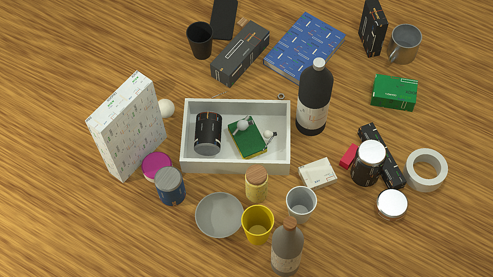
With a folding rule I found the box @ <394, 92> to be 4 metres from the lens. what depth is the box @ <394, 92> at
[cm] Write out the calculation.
Distance from the camera = 400.0 cm (as stated)
Answer: 400.0 cm
